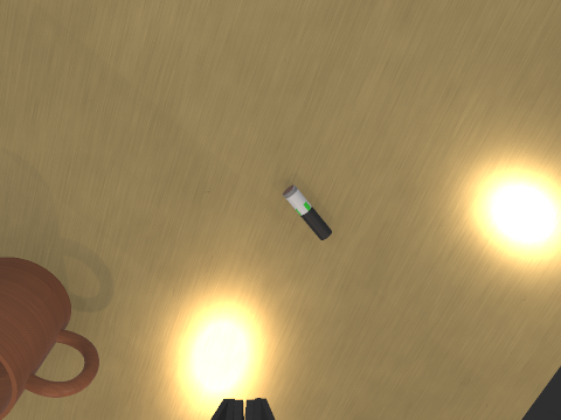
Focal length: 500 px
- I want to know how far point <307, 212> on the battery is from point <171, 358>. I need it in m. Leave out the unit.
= 0.17
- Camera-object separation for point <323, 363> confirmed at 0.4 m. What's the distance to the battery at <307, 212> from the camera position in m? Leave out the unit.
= 0.338
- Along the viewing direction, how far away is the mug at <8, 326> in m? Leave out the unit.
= 0.311
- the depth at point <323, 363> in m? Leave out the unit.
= 0.4
